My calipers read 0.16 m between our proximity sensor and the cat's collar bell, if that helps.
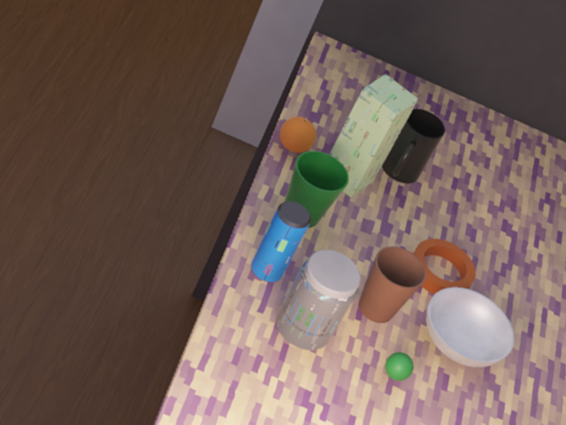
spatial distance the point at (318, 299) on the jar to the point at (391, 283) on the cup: 0.15 m
